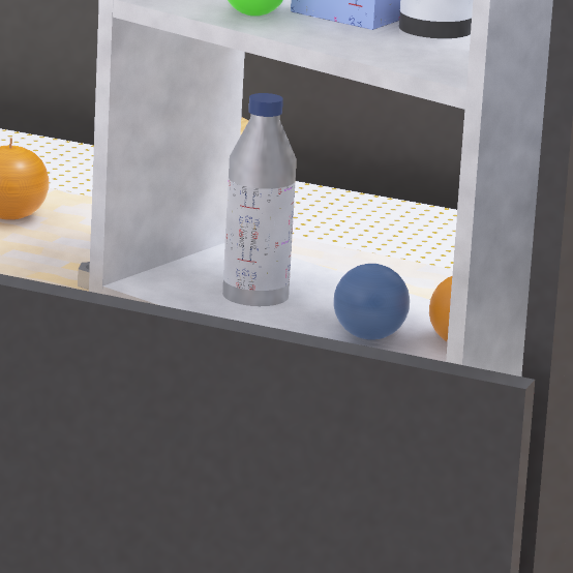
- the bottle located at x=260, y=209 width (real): 0.2ft.
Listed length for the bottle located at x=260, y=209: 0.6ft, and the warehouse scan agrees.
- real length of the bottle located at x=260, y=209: 0.6ft.
